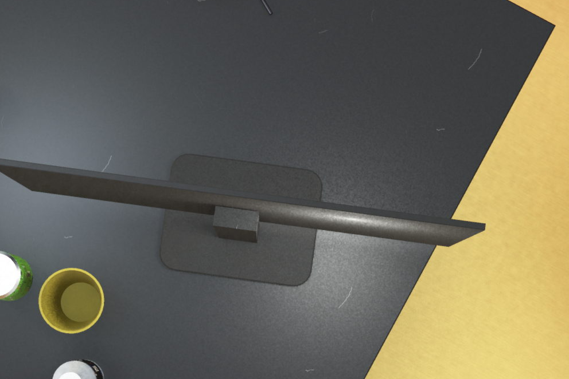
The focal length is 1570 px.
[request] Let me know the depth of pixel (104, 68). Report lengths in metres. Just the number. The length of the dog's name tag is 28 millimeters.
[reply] 2.28
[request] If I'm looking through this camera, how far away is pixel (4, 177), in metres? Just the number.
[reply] 2.26
